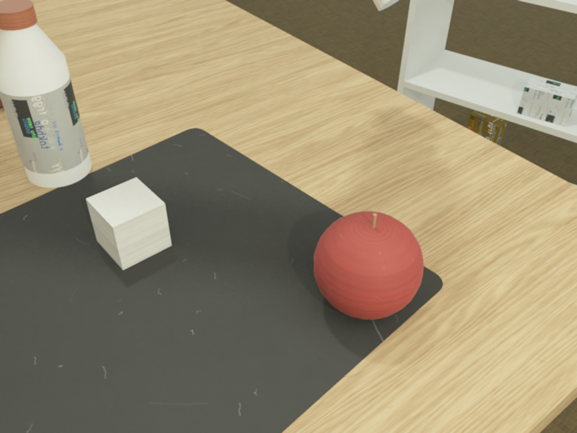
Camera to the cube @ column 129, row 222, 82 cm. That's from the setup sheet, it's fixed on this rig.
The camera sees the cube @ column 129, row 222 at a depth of 82 cm.
